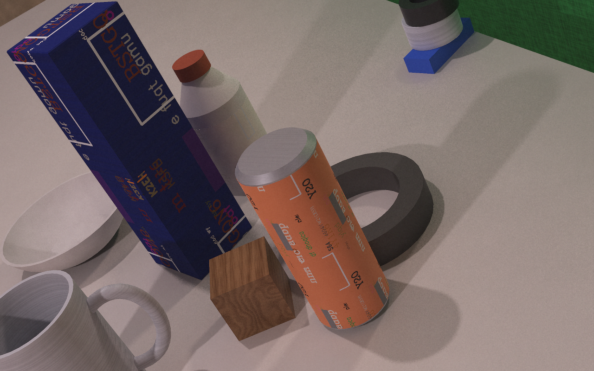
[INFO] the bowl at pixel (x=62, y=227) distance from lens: 78.2 cm.
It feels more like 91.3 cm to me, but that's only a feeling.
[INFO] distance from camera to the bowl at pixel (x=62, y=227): 78.2 cm.
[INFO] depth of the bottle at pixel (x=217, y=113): 65.4 cm.
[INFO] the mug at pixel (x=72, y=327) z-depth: 48.1 cm.
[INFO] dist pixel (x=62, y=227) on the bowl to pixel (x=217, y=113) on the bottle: 23.5 cm.
